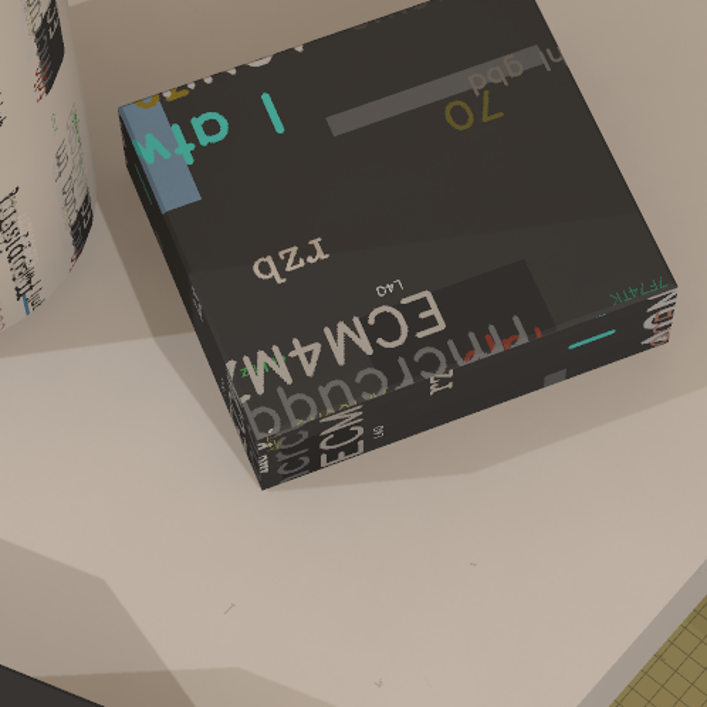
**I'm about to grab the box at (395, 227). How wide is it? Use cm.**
approximately 8.8 centimetres

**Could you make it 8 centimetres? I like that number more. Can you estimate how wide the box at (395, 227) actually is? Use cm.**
approximately 8.8 centimetres

